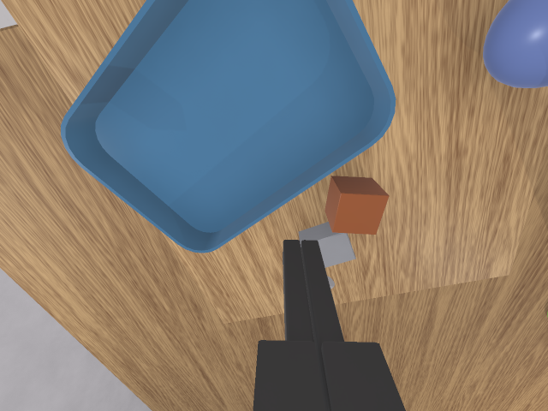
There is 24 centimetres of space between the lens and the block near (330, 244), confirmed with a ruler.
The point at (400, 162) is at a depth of 22.2 centimetres.
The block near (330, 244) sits 24 centimetres from the camera.
